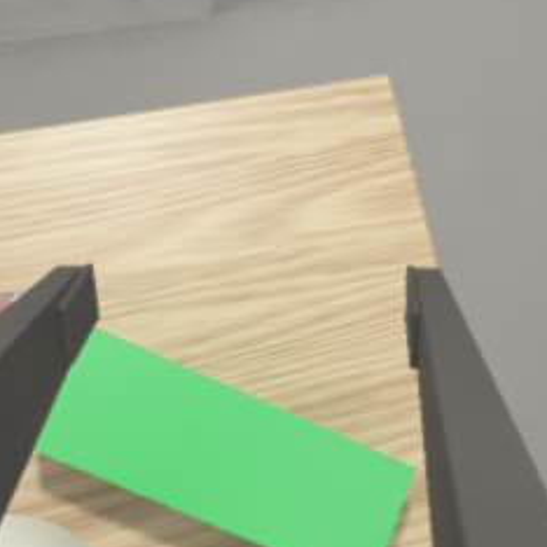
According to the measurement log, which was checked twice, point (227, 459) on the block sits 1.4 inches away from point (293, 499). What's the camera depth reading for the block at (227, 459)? The camera is 15.7 inches from the block at (227, 459).
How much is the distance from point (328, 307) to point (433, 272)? Straight line: 9.9 inches.
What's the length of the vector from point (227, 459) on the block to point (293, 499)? I get 1.4 inches.
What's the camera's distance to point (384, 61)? It's 53.2 inches away.
